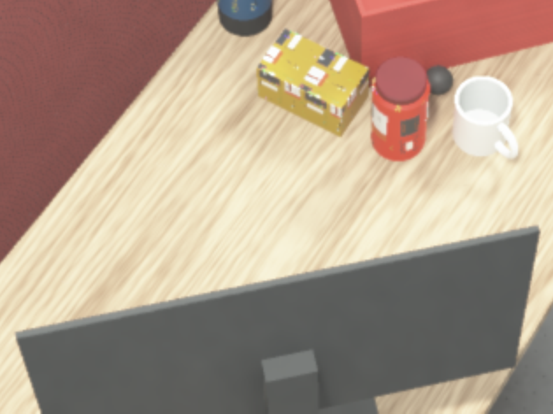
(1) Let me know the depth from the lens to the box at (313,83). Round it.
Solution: about 2.3 m
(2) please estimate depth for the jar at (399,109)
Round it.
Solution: about 2.2 m
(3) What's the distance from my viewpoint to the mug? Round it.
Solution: about 2.4 m
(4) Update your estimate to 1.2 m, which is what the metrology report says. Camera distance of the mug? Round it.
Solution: 1.2 m
